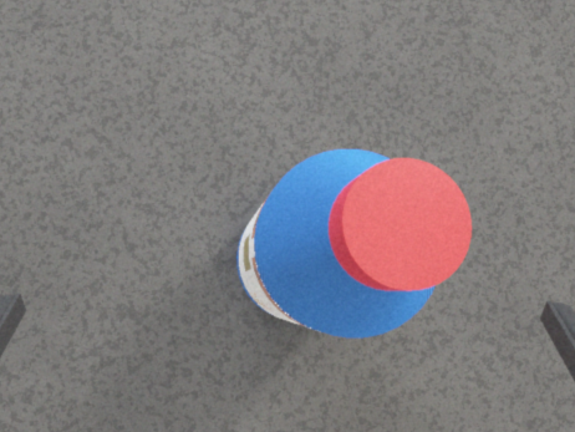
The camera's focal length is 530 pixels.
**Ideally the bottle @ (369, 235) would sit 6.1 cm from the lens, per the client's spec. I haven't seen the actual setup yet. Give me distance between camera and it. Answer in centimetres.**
~11.9 cm

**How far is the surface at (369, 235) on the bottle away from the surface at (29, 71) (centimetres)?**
~21 cm

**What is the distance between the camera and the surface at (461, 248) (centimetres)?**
~12.2 cm

